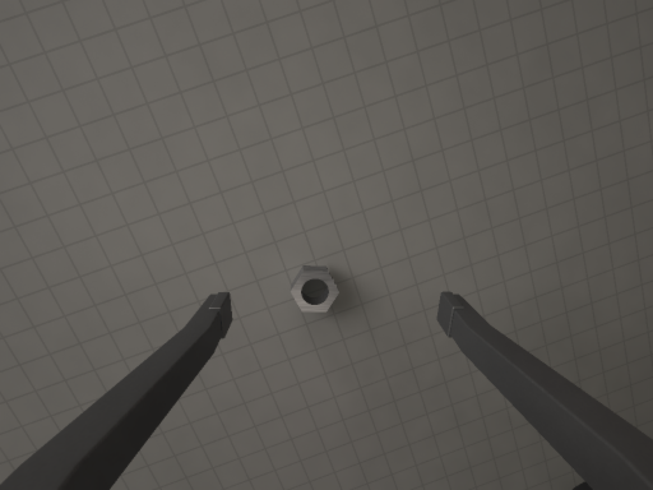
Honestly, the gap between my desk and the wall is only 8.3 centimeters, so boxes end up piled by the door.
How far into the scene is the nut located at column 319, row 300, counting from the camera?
Roughly 19.6 centimeters.
